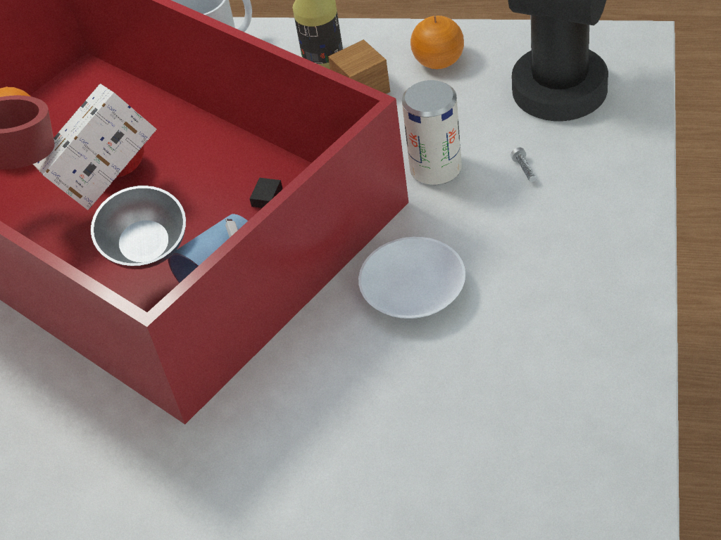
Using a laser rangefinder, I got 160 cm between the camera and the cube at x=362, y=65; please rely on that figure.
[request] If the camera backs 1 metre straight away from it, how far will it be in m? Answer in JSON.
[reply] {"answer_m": 2.6}
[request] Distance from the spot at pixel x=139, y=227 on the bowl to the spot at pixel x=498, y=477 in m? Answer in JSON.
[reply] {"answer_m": 0.51}
